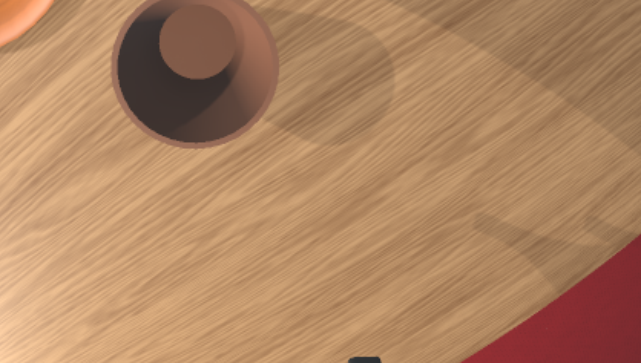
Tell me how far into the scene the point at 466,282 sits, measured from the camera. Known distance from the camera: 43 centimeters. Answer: 43 centimeters
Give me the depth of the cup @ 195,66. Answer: approximately 31 centimeters
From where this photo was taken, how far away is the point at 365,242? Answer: approximately 39 centimeters
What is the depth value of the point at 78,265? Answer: approximately 35 centimeters
